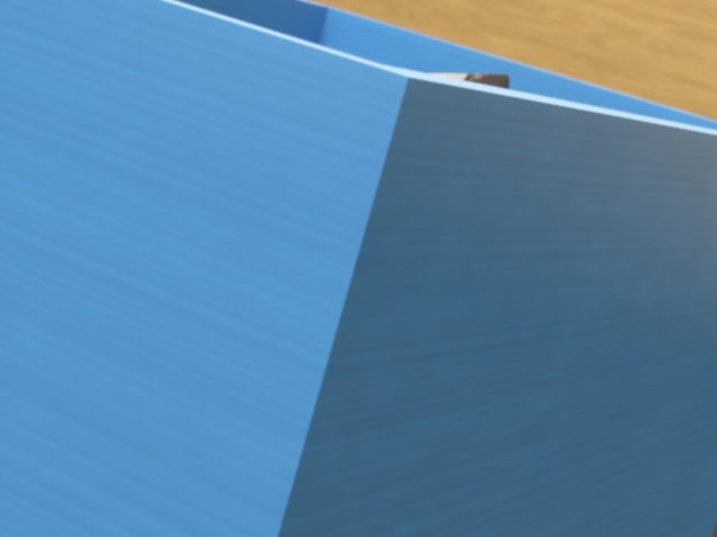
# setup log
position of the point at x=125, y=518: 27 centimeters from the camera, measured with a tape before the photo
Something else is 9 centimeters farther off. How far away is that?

36 centimeters

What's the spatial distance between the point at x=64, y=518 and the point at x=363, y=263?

7.3 centimeters

